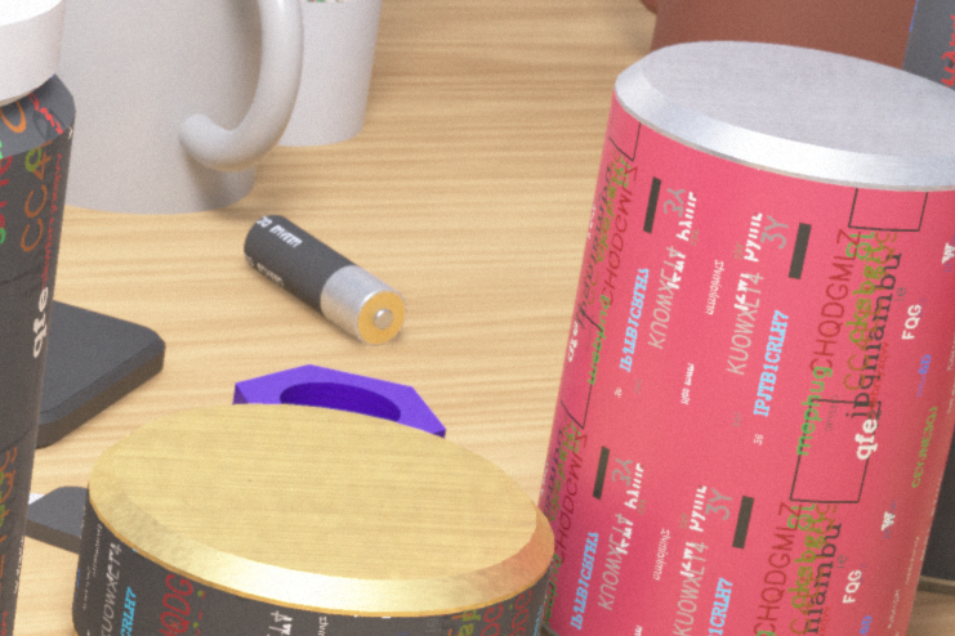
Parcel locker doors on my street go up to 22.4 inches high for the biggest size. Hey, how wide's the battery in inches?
0.5 inches.
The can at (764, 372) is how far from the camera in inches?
24 inches.
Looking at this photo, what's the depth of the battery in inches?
31.3 inches.
